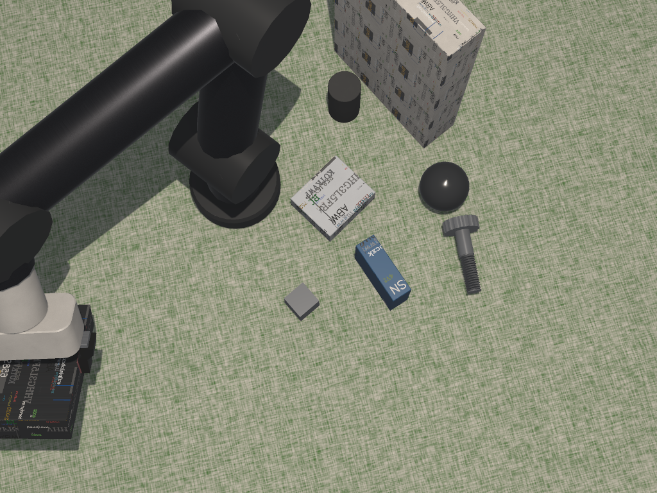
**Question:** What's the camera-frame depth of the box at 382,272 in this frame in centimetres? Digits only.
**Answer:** 116.7

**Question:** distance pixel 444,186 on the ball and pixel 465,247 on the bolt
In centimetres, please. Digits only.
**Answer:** 8.6

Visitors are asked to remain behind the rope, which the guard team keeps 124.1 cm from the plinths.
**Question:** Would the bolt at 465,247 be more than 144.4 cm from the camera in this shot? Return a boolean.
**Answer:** false

